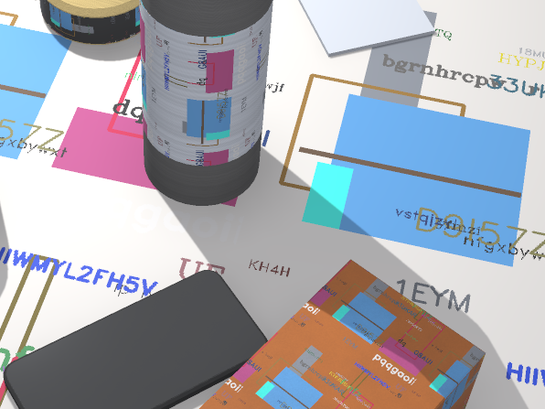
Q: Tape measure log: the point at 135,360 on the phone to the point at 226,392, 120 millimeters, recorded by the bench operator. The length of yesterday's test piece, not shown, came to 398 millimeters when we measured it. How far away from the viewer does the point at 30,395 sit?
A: 932 millimeters
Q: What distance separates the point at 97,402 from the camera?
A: 932 millimeters
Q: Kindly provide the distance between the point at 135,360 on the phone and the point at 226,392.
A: 120 millimeters
